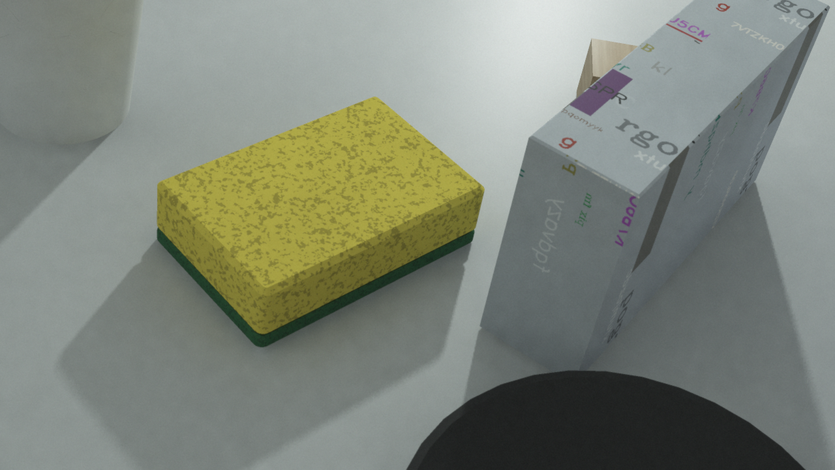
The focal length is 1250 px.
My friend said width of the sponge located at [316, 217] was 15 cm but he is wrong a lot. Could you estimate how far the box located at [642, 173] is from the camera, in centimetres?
39.7 cm.
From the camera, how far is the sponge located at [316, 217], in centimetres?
45.2 cm.
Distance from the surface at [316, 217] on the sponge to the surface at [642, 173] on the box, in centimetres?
12.2 cm.
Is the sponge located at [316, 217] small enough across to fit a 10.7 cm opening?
Yes.
